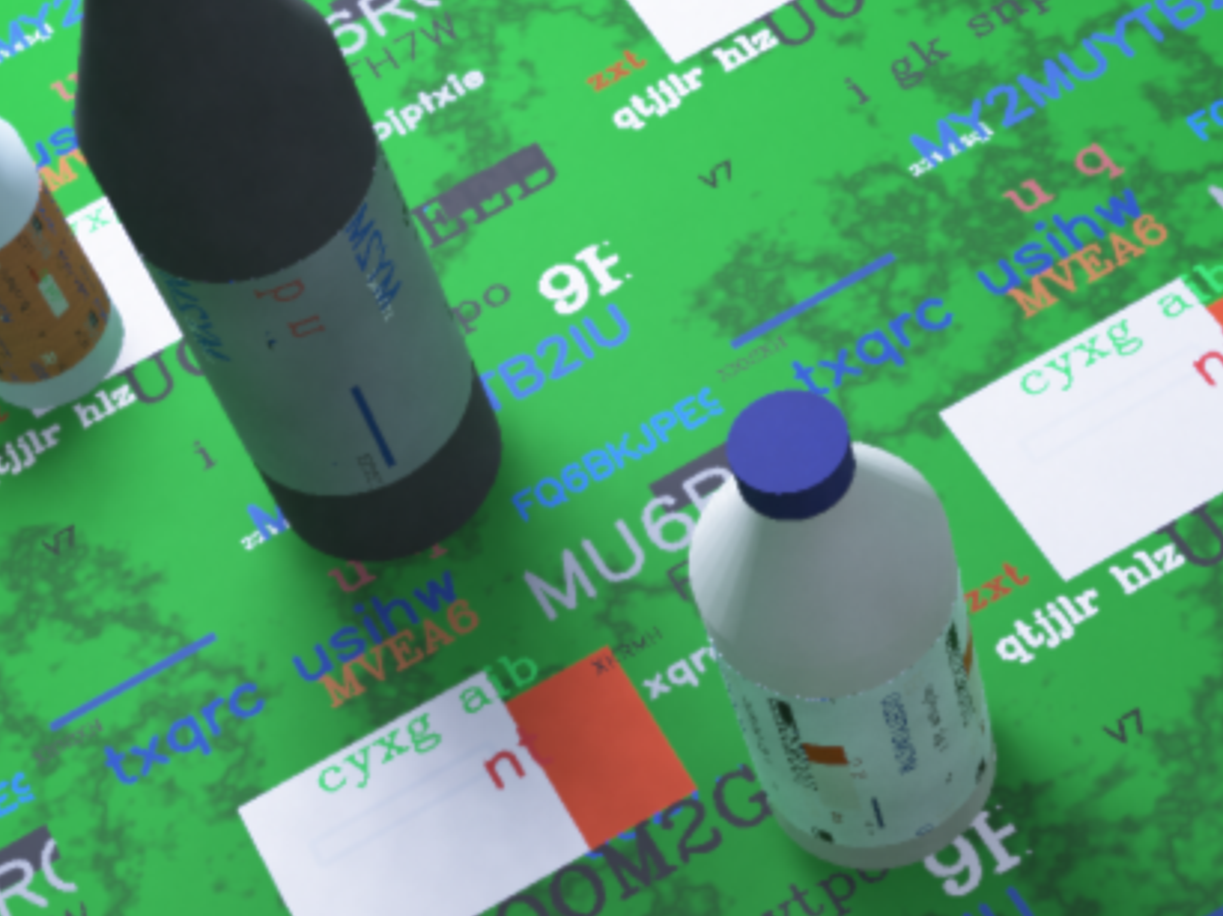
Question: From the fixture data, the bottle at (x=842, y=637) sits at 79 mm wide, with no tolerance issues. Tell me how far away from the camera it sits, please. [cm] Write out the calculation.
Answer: Actual span = 7.9 cm (given)
Edges: (719, 668), (962, 587)
Span in pixels = √((962 − 719)² + (668 − 587)²) = 256 px
Focal length ≈ 3050 px
Distance = focal length × actual span / span in pixels = 3050 × 7.9 / 256 = 94.1 cm
